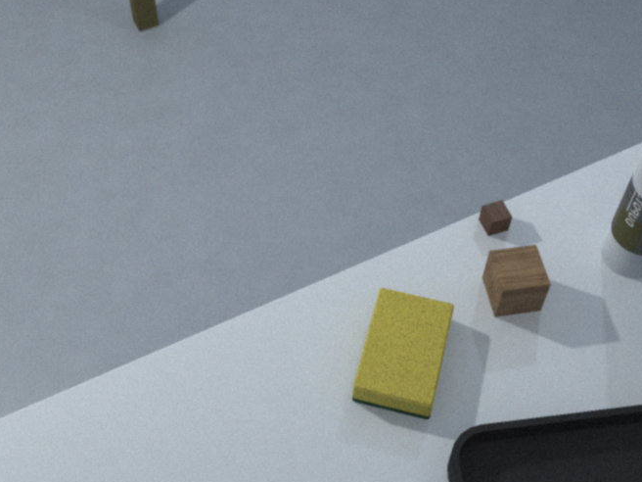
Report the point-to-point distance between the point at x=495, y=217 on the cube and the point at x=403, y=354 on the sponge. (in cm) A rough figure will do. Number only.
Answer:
19
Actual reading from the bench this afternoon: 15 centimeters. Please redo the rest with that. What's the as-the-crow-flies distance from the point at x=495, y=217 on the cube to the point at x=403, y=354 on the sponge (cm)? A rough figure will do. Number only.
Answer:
15
